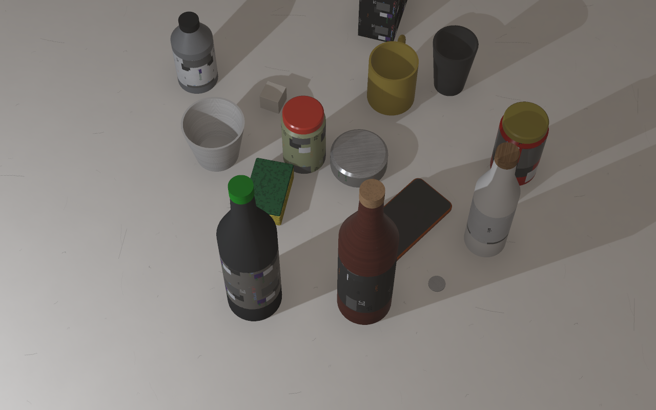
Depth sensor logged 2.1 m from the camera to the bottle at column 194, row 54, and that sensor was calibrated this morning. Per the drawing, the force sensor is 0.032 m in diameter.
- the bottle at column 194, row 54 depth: 2.1 m
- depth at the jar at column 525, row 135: 1.96 m
